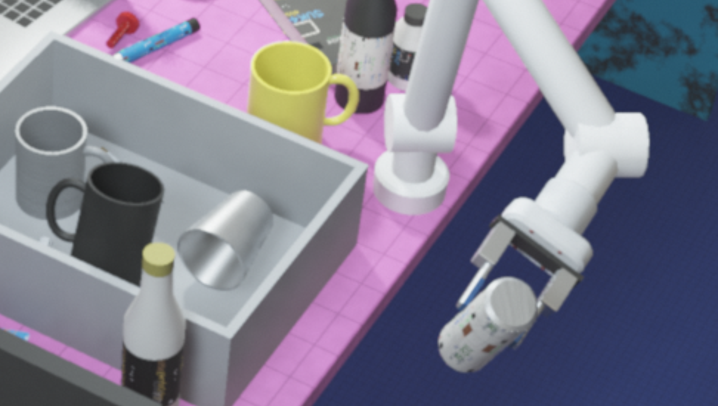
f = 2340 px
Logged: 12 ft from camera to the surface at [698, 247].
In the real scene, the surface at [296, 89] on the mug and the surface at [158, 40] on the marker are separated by 0.6 ft, point to point.
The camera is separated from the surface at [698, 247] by 12 ft.
